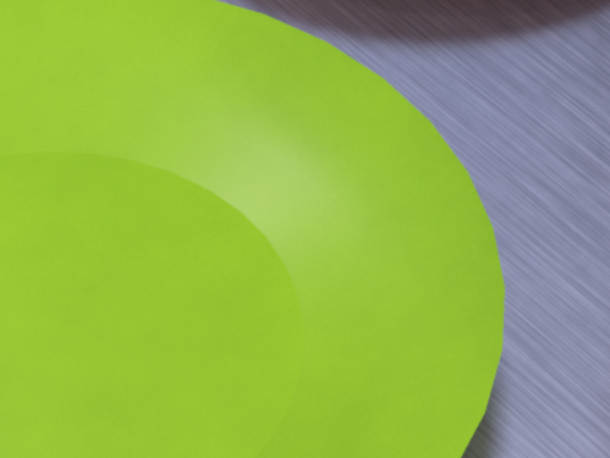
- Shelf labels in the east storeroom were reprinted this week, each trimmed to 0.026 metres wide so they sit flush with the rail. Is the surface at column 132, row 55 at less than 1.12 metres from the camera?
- yes
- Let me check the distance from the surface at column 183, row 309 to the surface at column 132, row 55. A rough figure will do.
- approximately 0.09 metres
